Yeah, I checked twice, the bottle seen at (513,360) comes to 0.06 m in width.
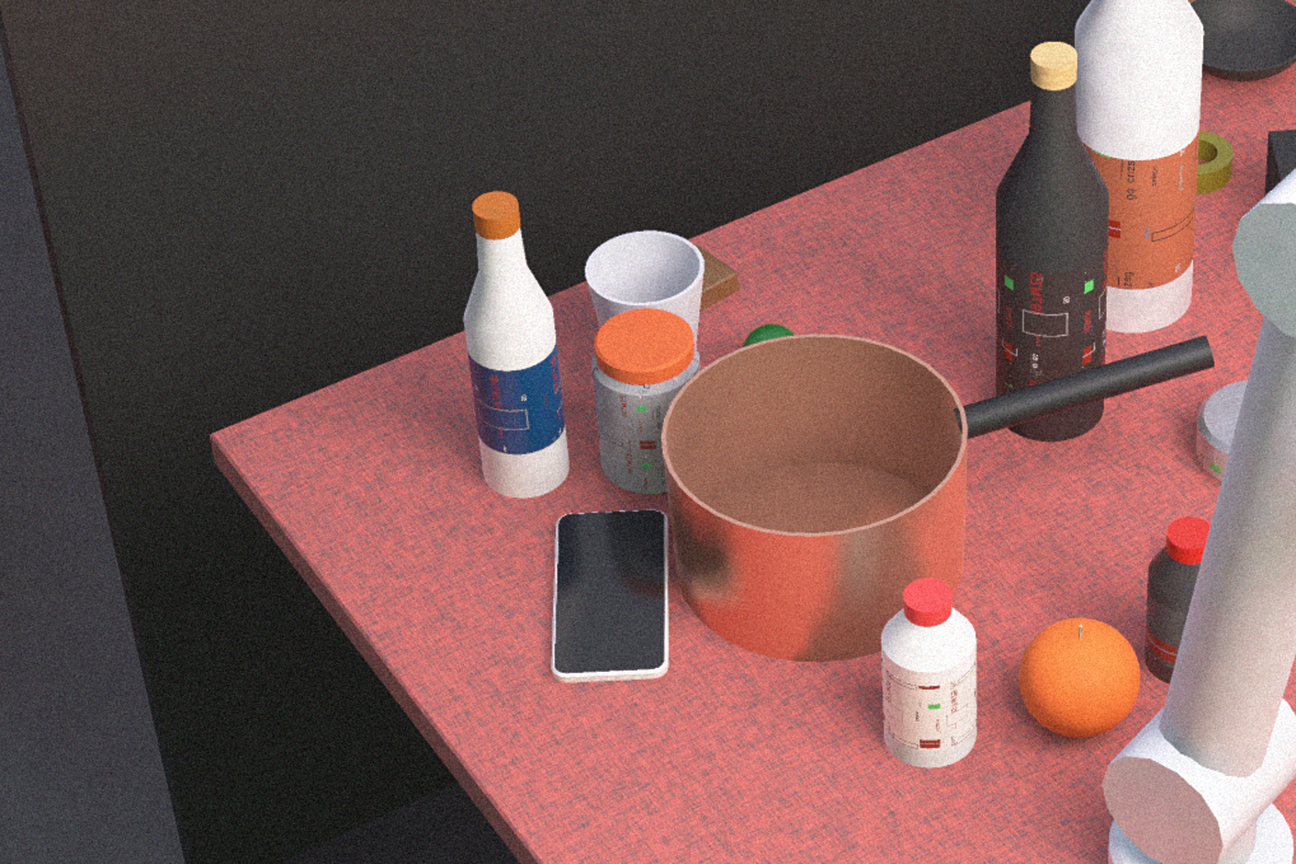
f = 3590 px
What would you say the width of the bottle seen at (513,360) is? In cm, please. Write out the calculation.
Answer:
Physical size = 6.0 cm (given)
Answer: 6.0 cm
